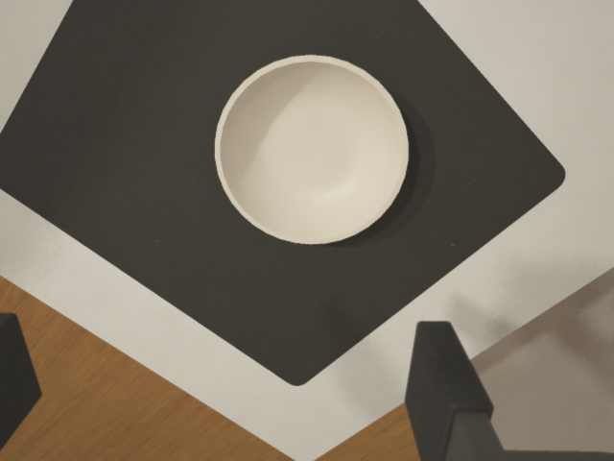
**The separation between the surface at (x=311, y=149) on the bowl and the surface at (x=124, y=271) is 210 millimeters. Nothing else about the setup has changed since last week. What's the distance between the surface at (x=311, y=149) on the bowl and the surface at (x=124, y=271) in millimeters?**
210 millimeters.

